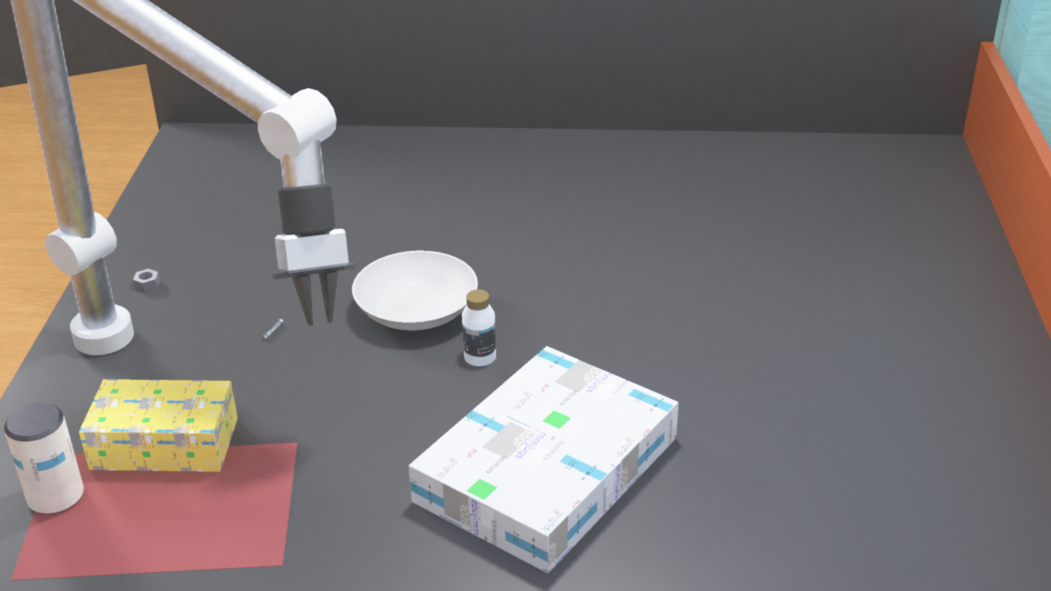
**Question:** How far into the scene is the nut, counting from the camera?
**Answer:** About 1.96 m.

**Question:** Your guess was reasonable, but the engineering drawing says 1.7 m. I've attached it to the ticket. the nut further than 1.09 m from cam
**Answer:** Yes.

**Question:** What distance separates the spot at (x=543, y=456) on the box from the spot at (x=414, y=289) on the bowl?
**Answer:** About 0.4 m.

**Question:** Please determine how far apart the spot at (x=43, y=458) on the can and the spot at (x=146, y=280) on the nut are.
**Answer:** About 0.41 m.

